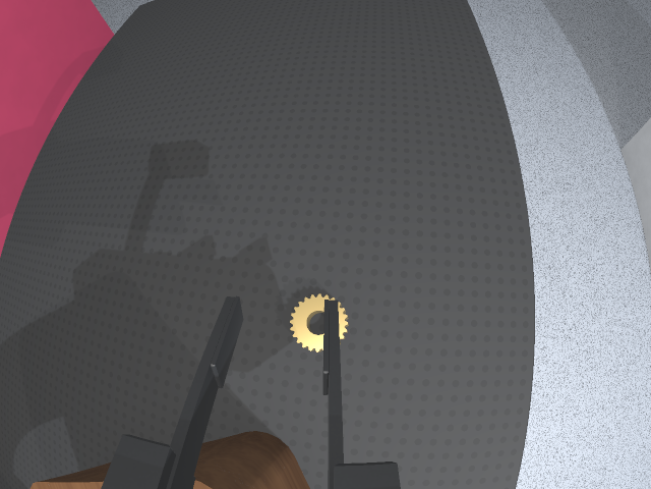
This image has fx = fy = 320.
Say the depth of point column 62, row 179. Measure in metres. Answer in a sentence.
Along the camera's viewing axis, point column 62, row 179 is 0.264 m out.
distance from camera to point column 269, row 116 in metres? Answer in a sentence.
Relative to the camera, point column 269, row 116 sits at a depth of 0.243 m.
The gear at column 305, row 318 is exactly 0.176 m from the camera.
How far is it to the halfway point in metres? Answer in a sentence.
Going by the figure you gave, it's 0.088 m.
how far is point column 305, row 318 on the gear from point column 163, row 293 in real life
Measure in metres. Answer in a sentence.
A string stretched from point column 305, row 318 on the gear to point column 163, row 293 would measure 0.108 m.
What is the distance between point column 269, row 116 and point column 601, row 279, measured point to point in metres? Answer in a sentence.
The vector from point column 269, row 116 to point column 601, row 279 has a length of 1.166 m.
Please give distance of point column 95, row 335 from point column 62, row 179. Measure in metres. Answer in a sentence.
Taking depth into account, point column 95, row 335 and point column 62, row 179 are 0.196 m apart.
